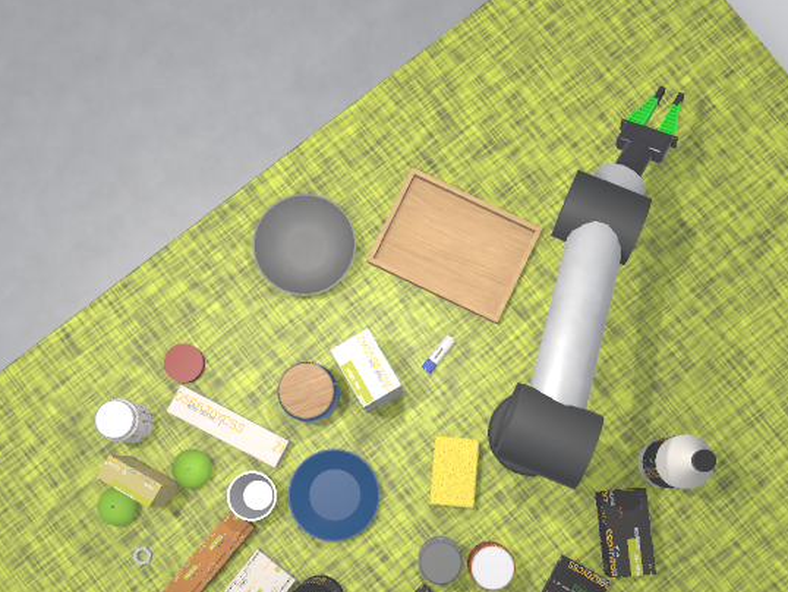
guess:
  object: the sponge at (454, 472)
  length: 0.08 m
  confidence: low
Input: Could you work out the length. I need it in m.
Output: 0.1 m
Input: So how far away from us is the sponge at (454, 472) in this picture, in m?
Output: 1.94 m
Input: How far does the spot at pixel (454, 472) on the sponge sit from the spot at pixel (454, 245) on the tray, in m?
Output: 0.36 m
